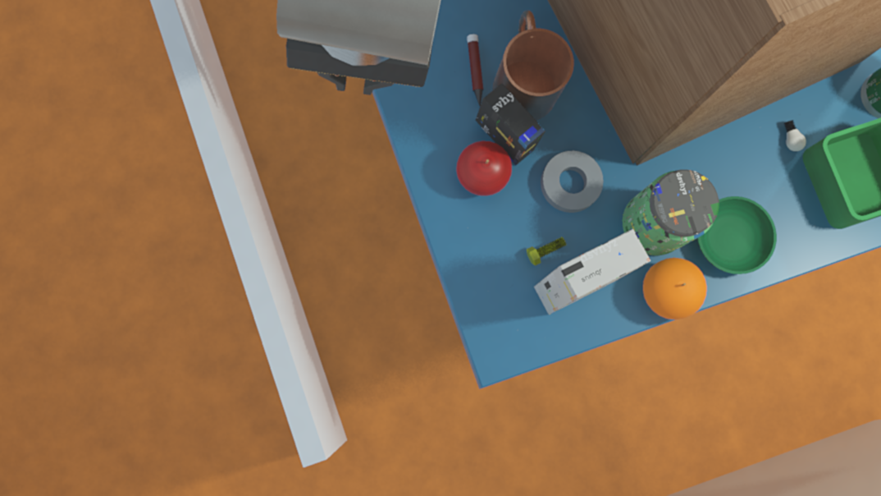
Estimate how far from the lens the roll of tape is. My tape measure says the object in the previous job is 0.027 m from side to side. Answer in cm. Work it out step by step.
Actual size ≈ 7.2 cm
Opposite edges: (550, 203), (593, 159)
Size in pixels = √((593 - 550)² + (203 - 159)²) = 62 px
Focal length ≈ 1150 px
Depth = focal length · actual size / size in pixels = 1150 · 7.2 / 62 = 133.5 cm
